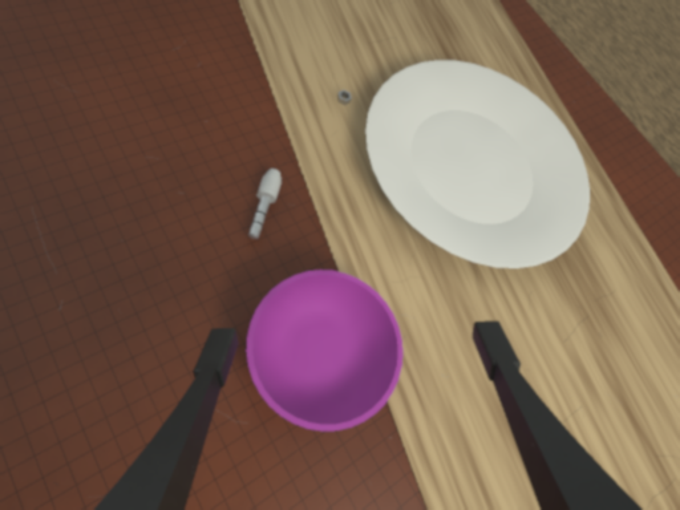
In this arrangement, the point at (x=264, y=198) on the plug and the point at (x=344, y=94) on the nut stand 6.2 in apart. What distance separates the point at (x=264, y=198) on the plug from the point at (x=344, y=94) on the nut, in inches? 6.2 in
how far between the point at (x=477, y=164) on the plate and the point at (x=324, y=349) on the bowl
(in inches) Roughly 10.2 in
